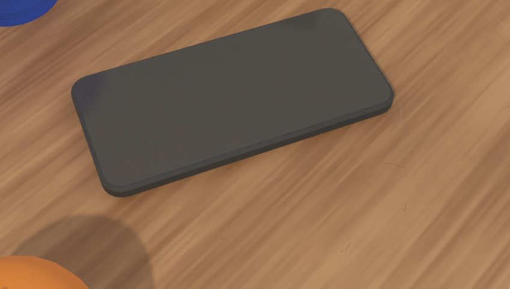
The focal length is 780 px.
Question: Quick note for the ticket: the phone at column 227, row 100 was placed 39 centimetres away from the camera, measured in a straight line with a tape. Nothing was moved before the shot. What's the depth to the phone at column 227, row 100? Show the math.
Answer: Distance from the camera ≈ 39.0 cm (from the question)
Answer: 39.0 cm
